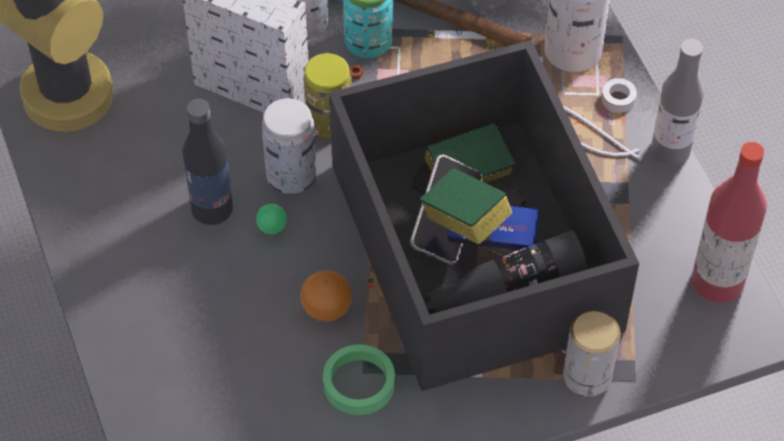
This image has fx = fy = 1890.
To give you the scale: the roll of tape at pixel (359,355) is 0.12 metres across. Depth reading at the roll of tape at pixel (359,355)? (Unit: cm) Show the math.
True size: about 12.0 cm (from the question)
Opposite edges: (324, 380), (393, 380)
Apparent size = 393 - 324 = 69 px
Depth = focal length * true size / apparent size = 1890 * 12.0 / 69 = 328.7 cm
